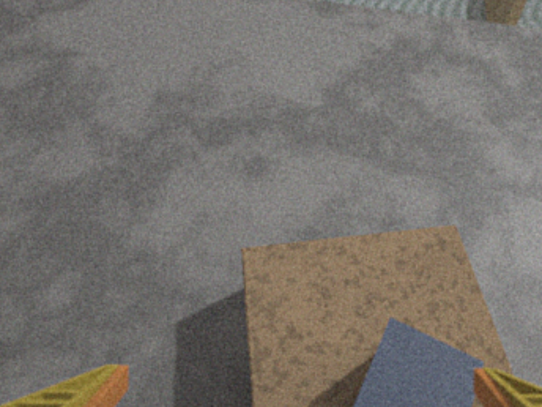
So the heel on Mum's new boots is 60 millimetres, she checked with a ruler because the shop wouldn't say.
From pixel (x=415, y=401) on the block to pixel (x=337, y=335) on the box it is 52 millimetres.
